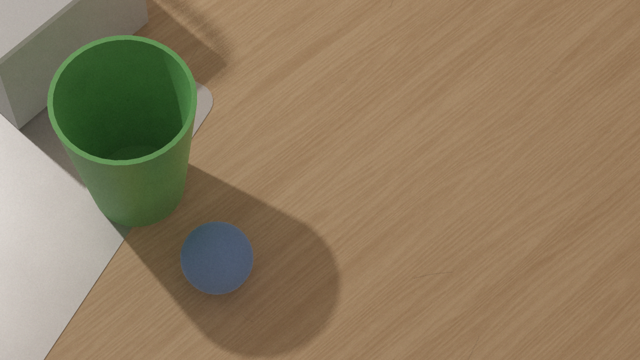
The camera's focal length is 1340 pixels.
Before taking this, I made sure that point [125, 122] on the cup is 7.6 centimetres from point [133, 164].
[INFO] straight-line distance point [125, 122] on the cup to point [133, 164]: 7.6 centimetres
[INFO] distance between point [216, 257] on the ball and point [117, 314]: 5.4 centimetres
